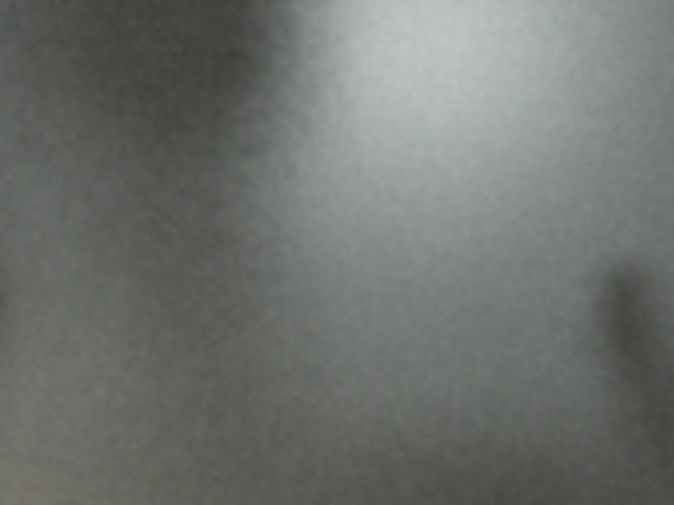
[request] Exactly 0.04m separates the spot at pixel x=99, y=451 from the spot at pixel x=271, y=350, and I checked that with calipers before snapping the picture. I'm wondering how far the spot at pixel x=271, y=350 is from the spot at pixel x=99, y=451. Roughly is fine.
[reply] In the real scene, the spot at pixel x=99, y=451 and the spot at pixel x=271, y=350 are separated by 0.04m, point to point.
